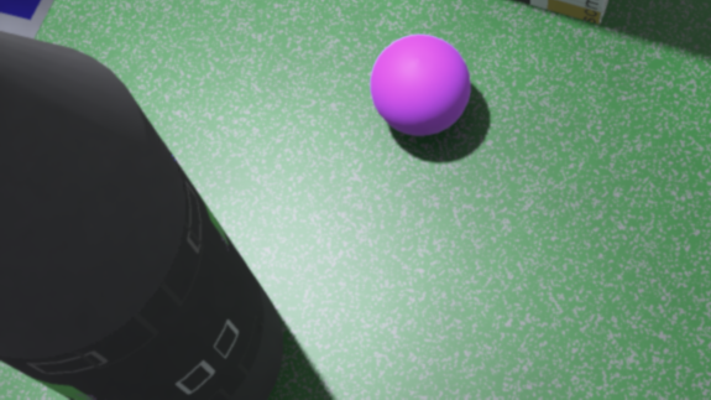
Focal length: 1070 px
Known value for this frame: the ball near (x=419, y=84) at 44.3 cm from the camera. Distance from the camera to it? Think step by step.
Depth = 44.3 cm (your figure)
There's nothing to calculate: the depth is 44.3 cm.
